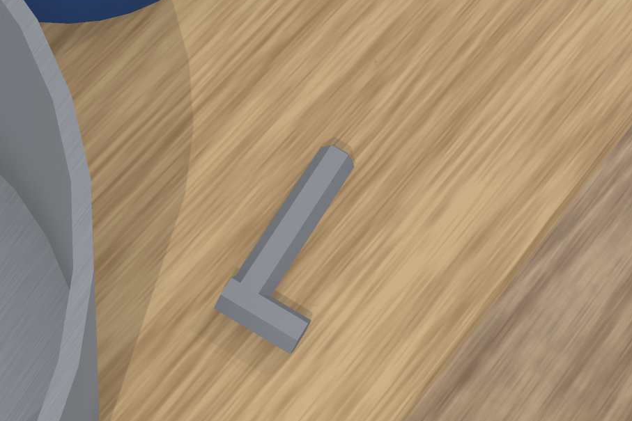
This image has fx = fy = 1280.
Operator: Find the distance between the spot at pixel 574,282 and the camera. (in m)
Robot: About 1.3m
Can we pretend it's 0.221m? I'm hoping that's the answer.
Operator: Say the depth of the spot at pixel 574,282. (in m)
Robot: About 1.3m
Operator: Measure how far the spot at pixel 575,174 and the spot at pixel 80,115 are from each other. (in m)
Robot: About 0.121m
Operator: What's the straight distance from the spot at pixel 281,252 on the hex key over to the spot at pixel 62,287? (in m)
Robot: About 0.049m
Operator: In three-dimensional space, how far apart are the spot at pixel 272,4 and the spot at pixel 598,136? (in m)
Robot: About 0.089m
